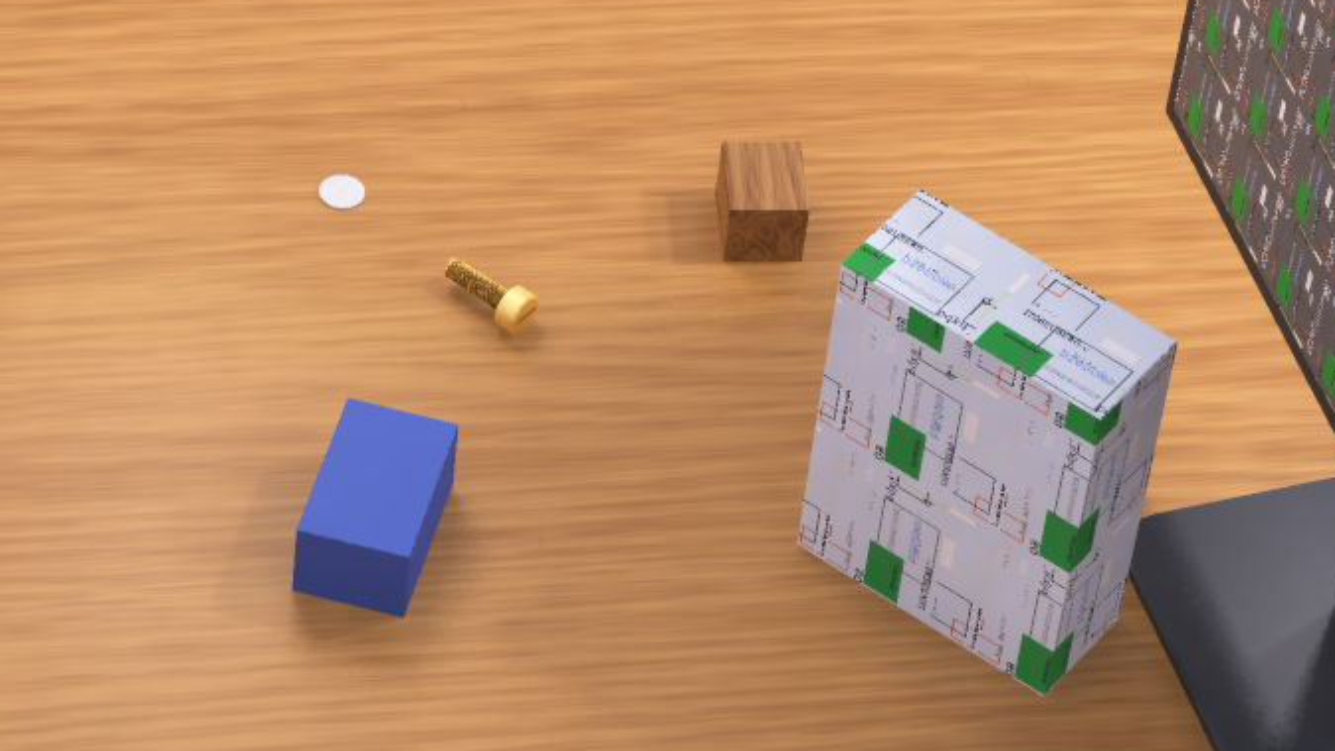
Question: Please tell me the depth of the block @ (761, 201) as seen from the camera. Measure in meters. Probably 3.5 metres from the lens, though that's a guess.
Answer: 3.4

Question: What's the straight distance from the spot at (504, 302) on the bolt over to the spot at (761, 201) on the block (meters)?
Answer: 0.15

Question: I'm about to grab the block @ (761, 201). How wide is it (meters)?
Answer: 0.05

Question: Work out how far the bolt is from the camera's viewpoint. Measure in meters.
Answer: 3.35

